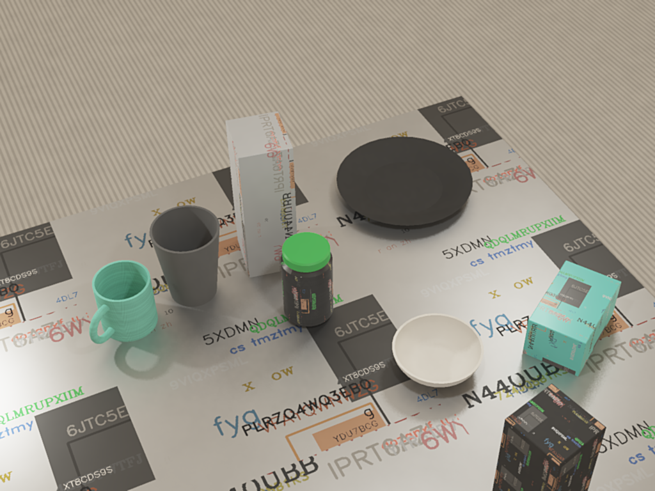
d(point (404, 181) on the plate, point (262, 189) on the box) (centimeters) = 31
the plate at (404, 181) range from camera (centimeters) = 154
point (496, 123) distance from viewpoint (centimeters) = 315
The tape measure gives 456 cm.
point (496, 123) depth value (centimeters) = 456
